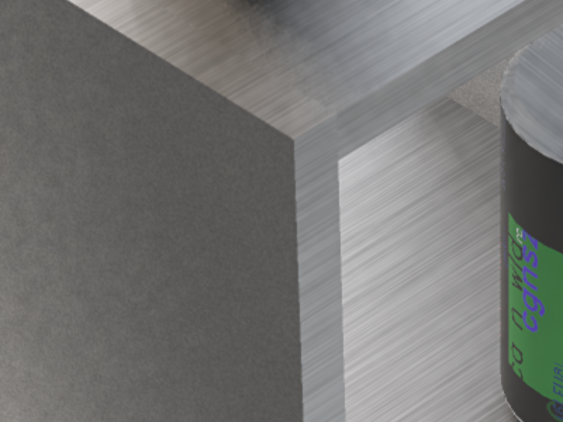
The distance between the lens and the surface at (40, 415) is 129.2 cm.
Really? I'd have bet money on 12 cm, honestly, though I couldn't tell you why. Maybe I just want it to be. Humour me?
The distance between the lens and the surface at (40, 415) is 129.2 cm.
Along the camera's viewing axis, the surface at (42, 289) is 126.1 cm out.
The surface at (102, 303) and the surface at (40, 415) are 6.2 cm apart.
